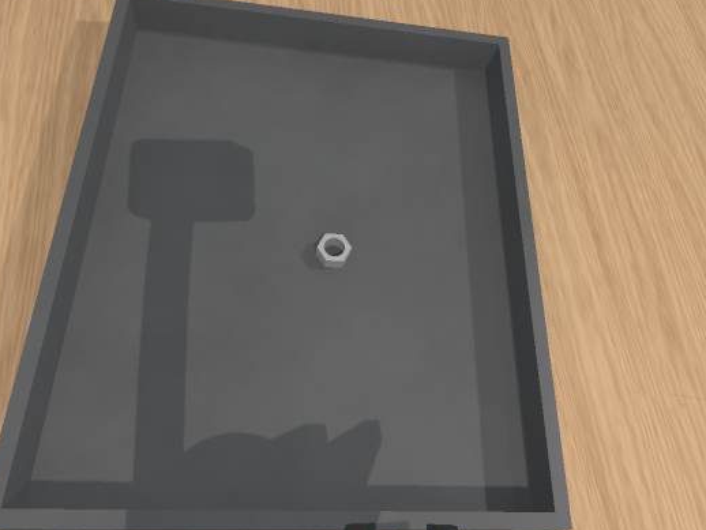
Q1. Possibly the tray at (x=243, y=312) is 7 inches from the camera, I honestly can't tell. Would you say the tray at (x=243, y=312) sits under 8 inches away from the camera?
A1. no

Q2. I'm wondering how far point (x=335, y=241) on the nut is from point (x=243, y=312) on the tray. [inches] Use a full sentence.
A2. Measured in 3D, the distance from point (x=243, y=312) on the tray to point (x=335, y=241) on the nut is 2 inches.

